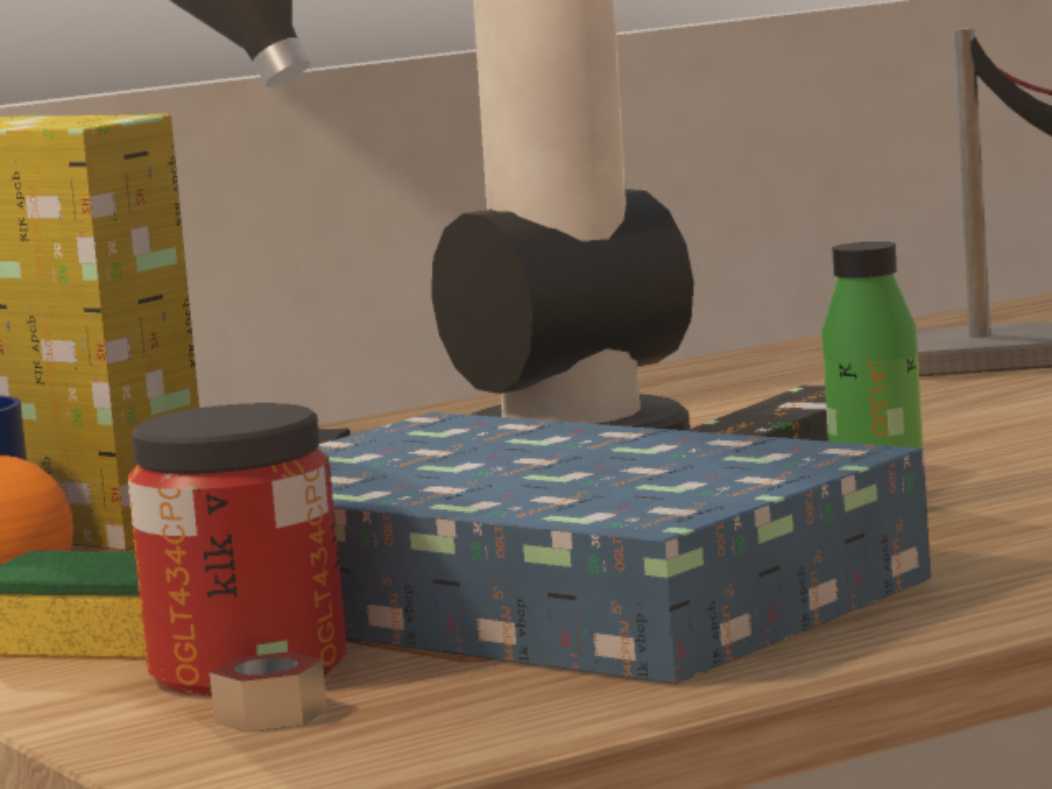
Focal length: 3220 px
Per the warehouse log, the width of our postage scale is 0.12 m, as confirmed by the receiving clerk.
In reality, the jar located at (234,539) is 0.08 m wide.
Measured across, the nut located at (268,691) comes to 0.04 m.
